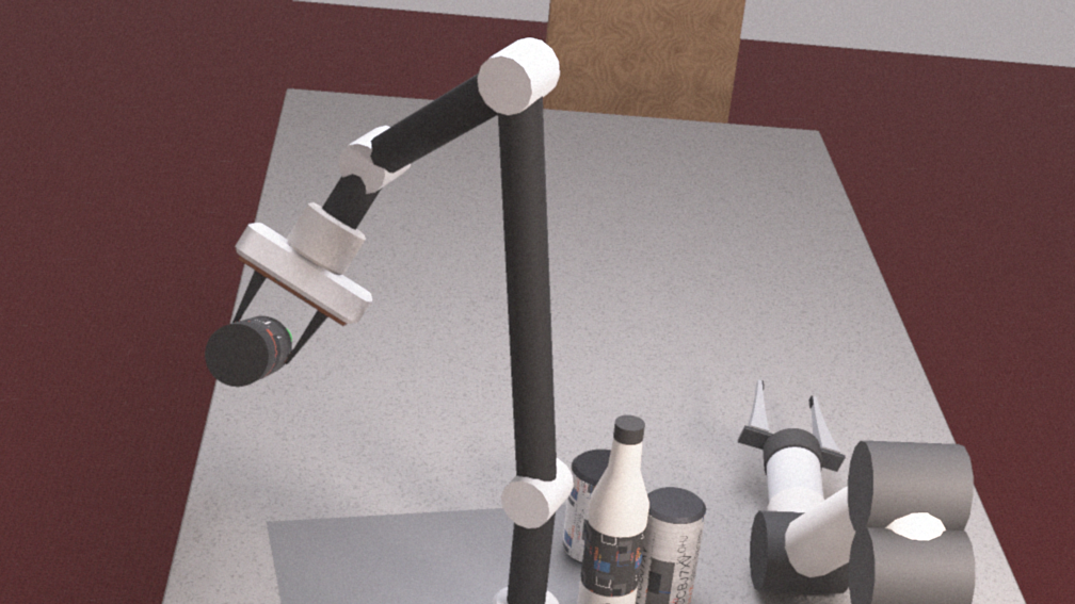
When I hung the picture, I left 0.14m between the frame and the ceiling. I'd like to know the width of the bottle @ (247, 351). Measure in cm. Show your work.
Distance ~ 167.8 cm
Edge pixels: (235, 322), (262, 377)
Apparent size = sqrt((262 - 235)**2 + (377 - 322)**2) = 61 px
Focal length ~ 1780 px
Real size = distance * apparent size / focal length = 167.8 * 61 / 1780 = 5.8 cm
